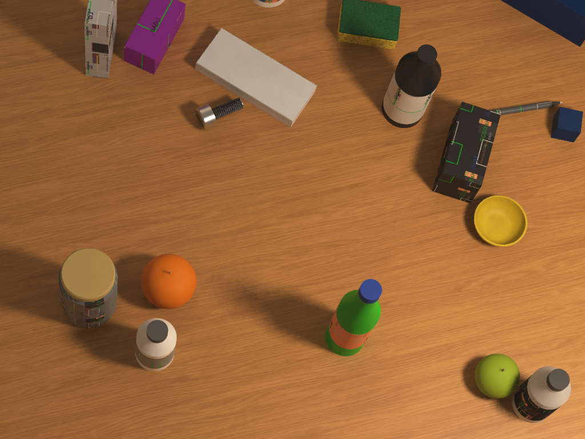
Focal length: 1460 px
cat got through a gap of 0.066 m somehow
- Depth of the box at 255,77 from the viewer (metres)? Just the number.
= 2.3
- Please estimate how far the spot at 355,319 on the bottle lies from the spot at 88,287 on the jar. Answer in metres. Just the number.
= 0.37
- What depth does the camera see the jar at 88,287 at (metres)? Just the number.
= 2.03
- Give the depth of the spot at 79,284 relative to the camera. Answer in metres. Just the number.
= 2.03
